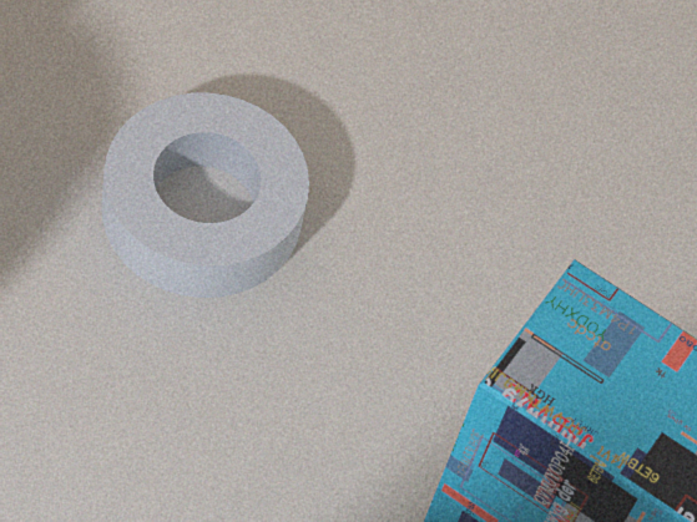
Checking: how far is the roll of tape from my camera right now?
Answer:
0.642 metres
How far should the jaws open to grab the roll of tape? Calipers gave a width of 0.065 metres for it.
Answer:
0.065 metres
